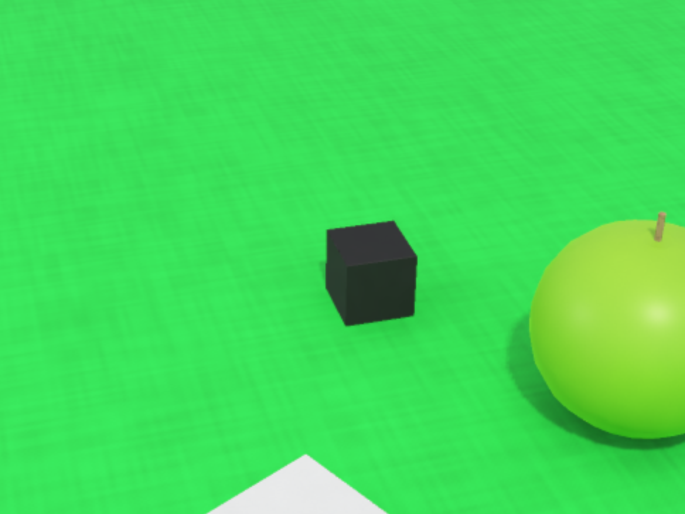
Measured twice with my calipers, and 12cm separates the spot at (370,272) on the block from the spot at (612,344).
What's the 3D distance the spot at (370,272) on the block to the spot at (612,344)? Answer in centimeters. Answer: 12cm
